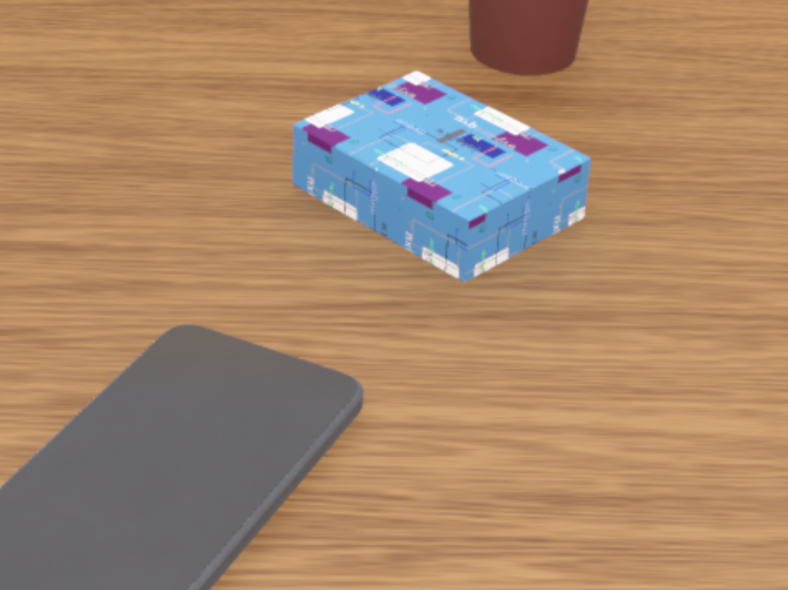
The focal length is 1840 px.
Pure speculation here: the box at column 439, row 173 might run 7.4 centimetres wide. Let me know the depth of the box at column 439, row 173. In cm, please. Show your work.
Physical span ≈ 10.1 cm
Endpoints: (317, 115), (555, 234)
Span in pixels = √((555 - 317)² + (234 - 115)²) = 266 px
Distance from the camera = focal length · physical span / span in pixels = 1840 · 10.1 / 266 = 69.9 cm
